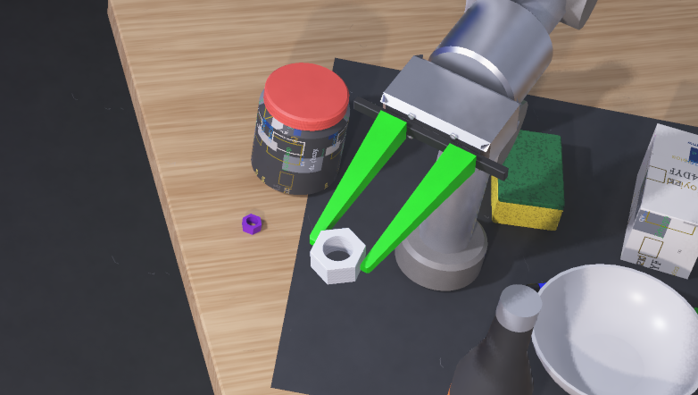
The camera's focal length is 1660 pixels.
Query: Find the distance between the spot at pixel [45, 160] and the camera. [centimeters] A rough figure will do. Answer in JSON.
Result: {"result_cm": 275}
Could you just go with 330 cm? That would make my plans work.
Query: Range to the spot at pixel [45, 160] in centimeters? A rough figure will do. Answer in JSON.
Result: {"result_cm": 275}
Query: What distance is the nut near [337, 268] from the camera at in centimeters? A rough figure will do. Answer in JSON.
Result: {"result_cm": 109}
